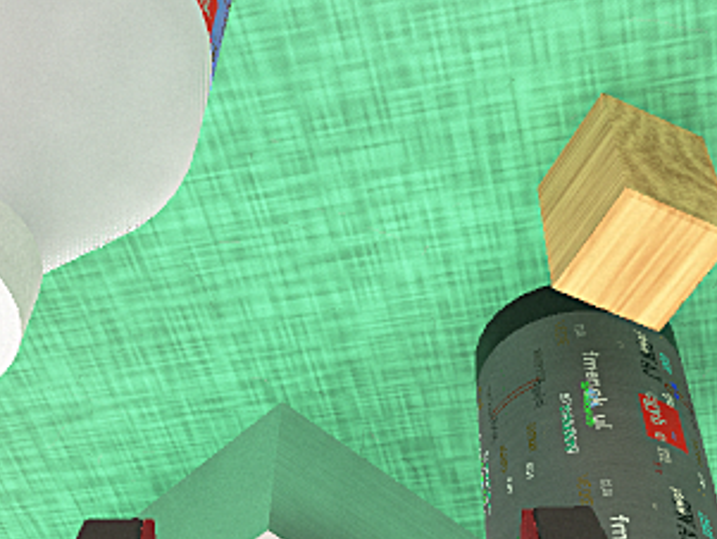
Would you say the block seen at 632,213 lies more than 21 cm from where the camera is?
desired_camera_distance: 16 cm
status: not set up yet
yes
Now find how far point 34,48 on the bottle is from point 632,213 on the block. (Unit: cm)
The distance is about 18 cm.
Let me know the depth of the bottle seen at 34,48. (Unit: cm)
Roughly 19.3 cm.
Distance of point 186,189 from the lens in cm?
It's 38.7 cm away.
